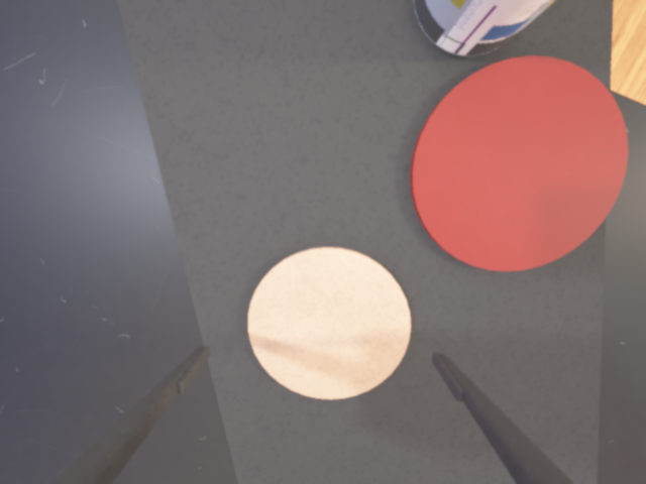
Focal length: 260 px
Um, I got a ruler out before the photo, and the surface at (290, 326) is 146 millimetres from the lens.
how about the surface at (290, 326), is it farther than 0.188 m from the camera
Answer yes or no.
no
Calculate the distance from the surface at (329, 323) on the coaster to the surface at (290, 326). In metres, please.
It comes to 0.022 m.
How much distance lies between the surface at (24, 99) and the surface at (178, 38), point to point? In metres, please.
Straight line: 0.087 m.
